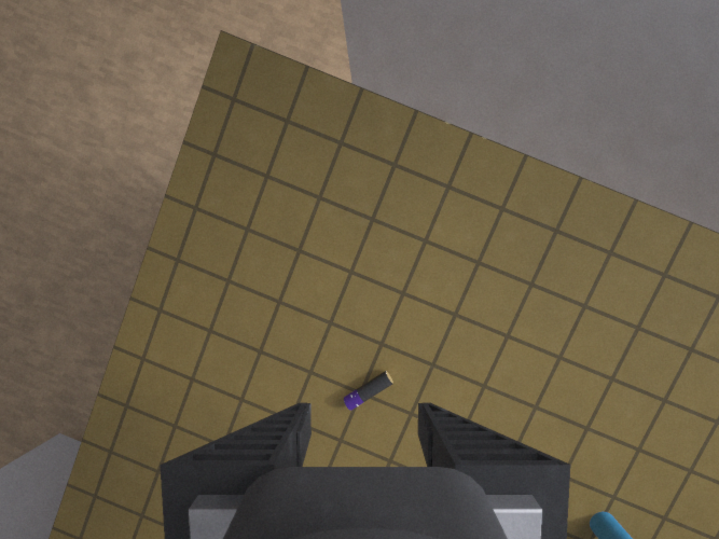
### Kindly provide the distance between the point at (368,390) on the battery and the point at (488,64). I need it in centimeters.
59.6

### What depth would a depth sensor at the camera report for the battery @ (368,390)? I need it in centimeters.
30.7

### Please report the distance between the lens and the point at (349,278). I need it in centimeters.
31.5

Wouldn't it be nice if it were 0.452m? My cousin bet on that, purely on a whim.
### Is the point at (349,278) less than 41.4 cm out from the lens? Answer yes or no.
Yes

